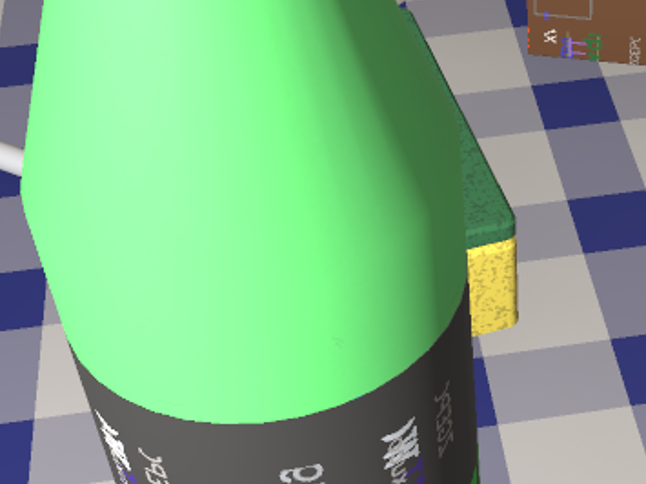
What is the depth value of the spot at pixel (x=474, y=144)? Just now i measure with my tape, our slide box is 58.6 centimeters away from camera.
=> 35.9 centimeters.
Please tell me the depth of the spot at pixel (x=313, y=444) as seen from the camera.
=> 19.7 centimeters.
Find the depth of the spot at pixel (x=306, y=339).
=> 18.4 centimeters.
